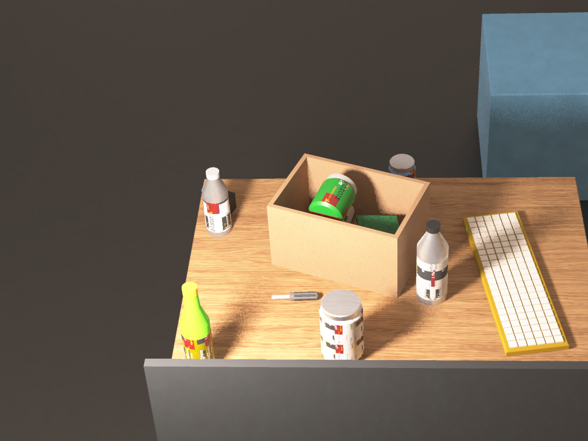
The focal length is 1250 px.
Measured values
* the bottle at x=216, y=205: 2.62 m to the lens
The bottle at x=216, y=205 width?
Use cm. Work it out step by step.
Distance from the camera: about 262.0 cm (from the question)
Opposite edges: (203, 203), (228, 201)
Size in the image = sqrt((228 - 203)^2 + (203 - 201)^2) = 25 px
Real size = distance from the camera * size in the image / focal length = 262.0 * 25 / 1250 = 5.2 cm
